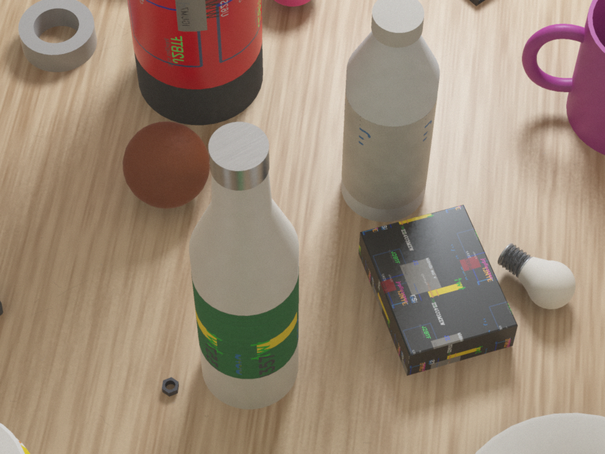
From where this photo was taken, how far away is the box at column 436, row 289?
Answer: 94.3 cm or so.
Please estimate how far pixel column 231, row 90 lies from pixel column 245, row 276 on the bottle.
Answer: approx 25 cm
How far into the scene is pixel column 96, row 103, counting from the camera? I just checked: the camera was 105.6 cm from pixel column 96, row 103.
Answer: The camera is 105.6 cm from pixel column 96, row 103.
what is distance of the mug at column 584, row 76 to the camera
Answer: The depth is 100.1 cm.
